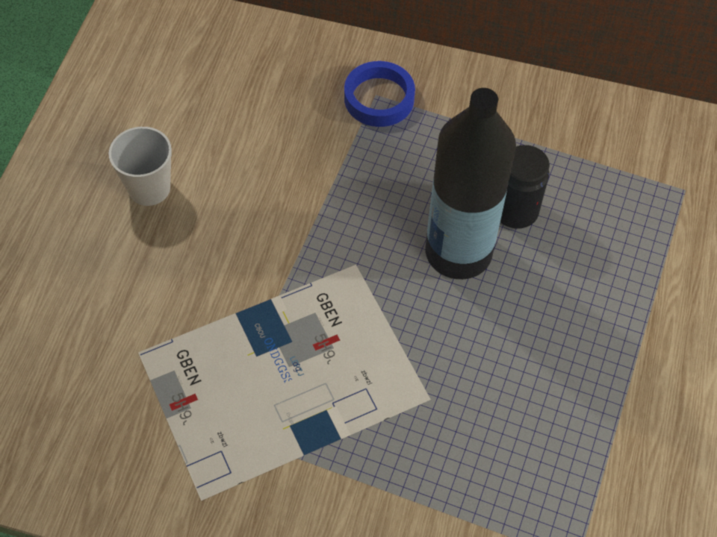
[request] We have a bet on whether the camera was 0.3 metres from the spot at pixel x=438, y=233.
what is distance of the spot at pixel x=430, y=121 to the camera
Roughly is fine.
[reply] approx. 1.6 metres
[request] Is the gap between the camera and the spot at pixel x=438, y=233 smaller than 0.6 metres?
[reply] nope
